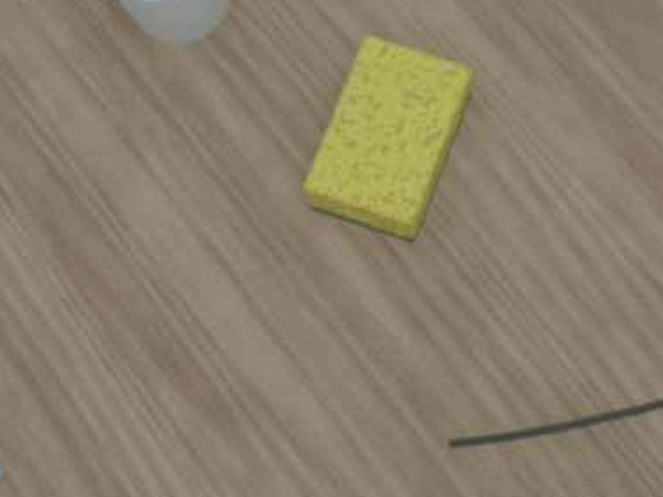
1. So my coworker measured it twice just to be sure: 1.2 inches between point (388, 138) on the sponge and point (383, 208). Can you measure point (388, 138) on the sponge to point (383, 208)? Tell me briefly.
The segment joining point (388, 138) on the sponge and point (383, 208) has a length of 1.2 inches.
